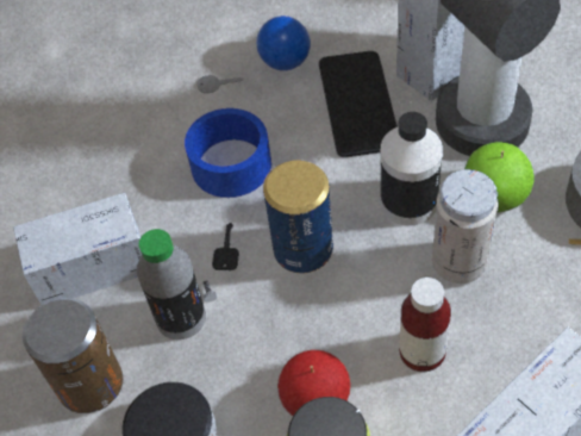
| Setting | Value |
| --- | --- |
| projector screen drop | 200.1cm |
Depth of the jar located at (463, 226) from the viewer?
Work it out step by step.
Physical span ≈ 5.7 cm
Endpoints: (435, 223), (492, 230)
Span in pixels = √((492 - 435)² + (230 - 223)²) = 57 px
Focal length ≈ 960 px
Depth = focal length × physical span / span in pixels = 960 × 5.7 / 57 = 96.0 cm
